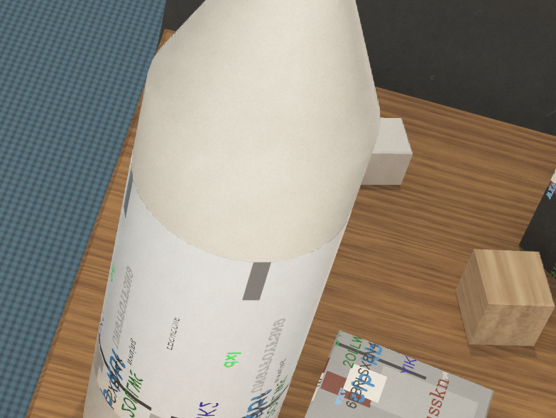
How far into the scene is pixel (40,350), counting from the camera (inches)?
roughly 58.4 inches

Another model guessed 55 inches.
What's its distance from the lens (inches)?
roughly 58.4 inches

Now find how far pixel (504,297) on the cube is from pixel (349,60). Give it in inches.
roughly 9.2 inches

